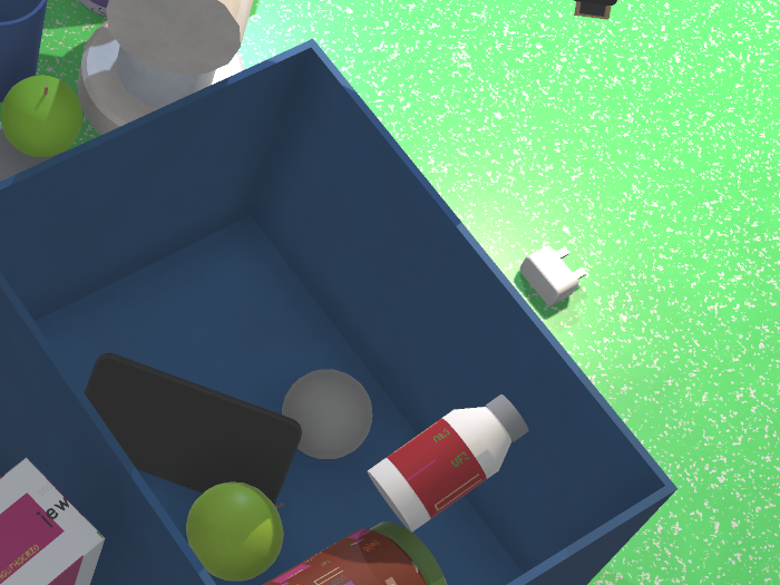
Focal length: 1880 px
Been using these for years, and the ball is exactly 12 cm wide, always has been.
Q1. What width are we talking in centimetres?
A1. 12

